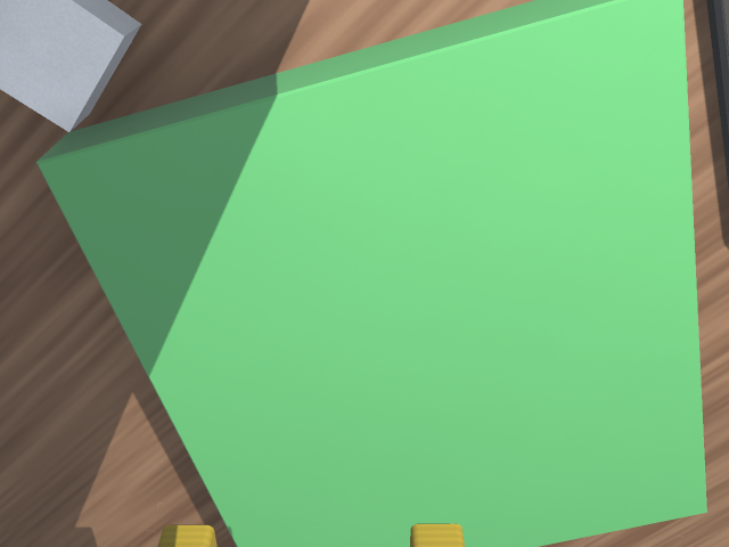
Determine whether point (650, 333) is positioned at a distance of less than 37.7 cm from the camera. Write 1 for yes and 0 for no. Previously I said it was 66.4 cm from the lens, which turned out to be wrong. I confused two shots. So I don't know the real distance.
1
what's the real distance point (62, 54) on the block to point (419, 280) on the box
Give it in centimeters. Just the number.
12.6
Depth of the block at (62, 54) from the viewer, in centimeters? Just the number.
20.3
